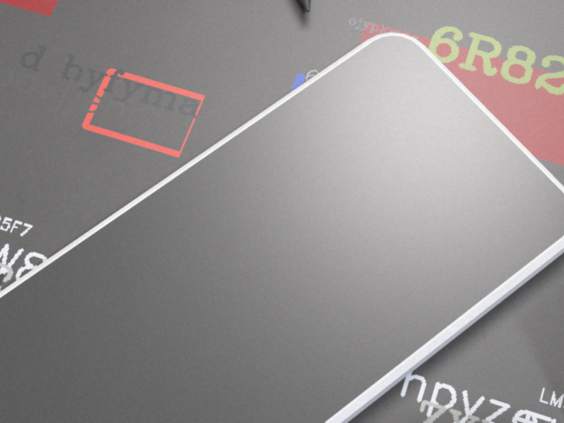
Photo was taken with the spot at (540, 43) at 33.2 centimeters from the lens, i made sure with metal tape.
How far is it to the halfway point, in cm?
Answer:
16.6
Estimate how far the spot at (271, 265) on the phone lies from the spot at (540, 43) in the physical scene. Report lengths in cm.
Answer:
10.1
